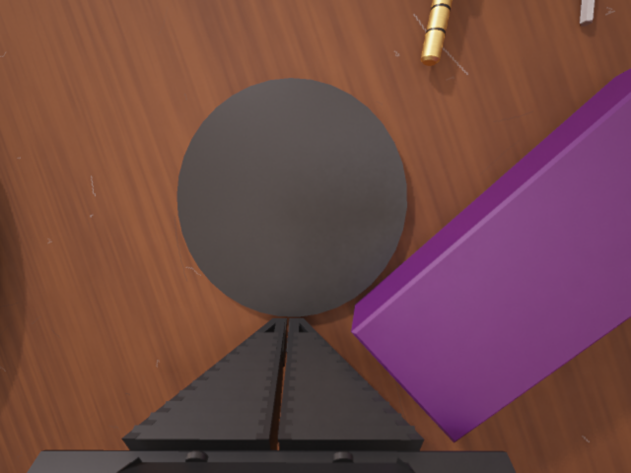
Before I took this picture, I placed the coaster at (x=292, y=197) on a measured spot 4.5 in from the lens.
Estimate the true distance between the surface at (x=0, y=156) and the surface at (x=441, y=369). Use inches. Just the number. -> 7.9
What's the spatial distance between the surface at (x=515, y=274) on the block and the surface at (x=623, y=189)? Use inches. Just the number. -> 1.2
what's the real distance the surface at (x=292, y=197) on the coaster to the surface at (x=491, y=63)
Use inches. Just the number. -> 3.2
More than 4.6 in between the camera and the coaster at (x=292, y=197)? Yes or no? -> no
